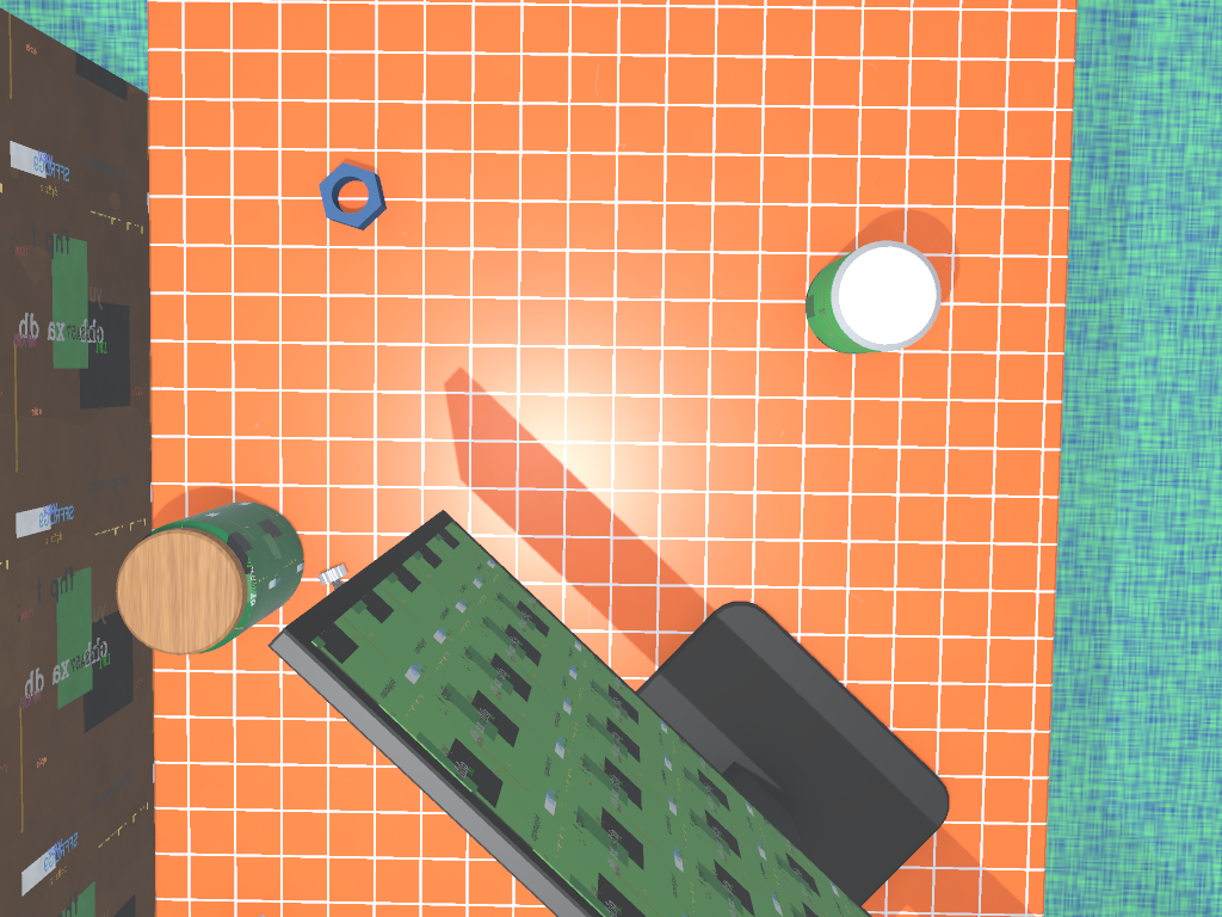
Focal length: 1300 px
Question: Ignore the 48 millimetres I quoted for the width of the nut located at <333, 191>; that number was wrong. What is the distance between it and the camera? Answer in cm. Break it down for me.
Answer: Actual span ≈ 4.7 cm
Edges: (319, 185), (385, 207)
Apparent span = sqrt((385 - 319)^2 + (207 - 185)^2) = 70 px
Distance from the camera = focal length * actual span / apparent span = 1300 * 4.7 / 70 = 87.3 cm
